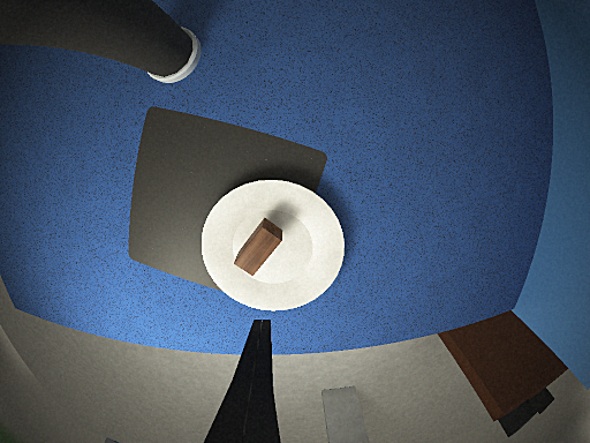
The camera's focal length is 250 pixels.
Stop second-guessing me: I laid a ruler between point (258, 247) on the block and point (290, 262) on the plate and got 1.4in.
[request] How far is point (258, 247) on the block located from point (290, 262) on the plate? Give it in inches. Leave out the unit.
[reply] 1.4
